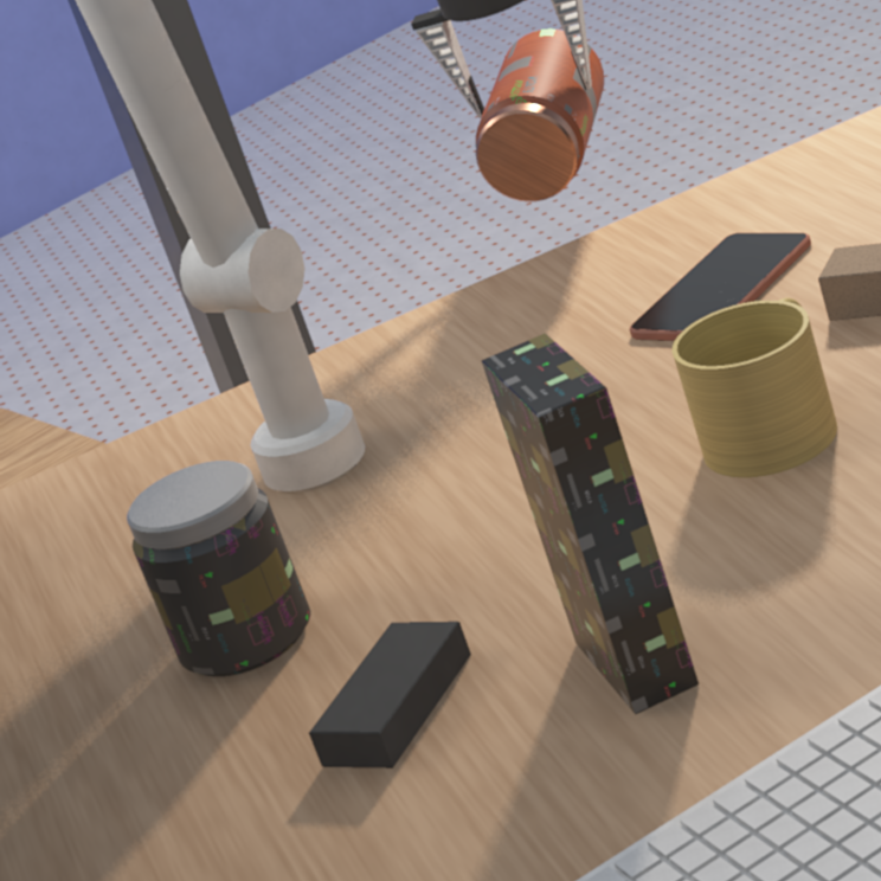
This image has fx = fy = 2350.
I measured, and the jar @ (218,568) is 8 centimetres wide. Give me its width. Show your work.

True size = 8.0 cm (your figure)
So the width is 8.0 cm.
